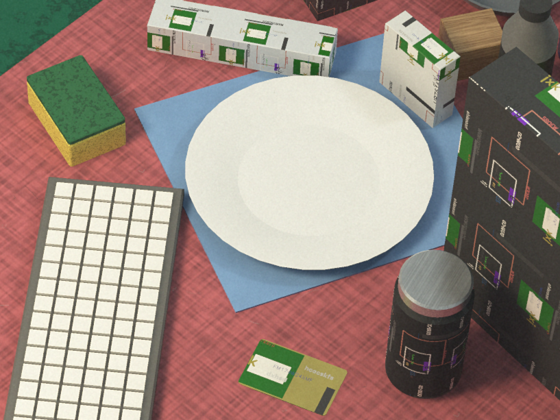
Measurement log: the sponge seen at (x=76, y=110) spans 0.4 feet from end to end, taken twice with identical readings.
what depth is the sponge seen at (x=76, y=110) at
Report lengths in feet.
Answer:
9.2 feet
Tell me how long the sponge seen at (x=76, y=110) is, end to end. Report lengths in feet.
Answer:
0.4 feet
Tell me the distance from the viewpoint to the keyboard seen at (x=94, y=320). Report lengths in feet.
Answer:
8.8 feet
